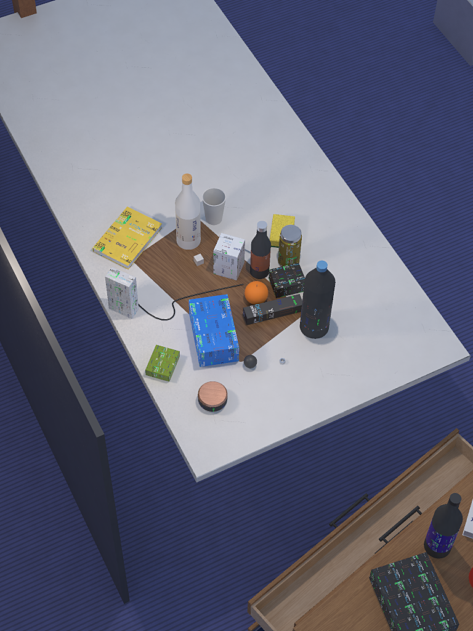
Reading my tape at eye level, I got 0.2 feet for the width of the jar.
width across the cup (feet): 0.2
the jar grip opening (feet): 0.2
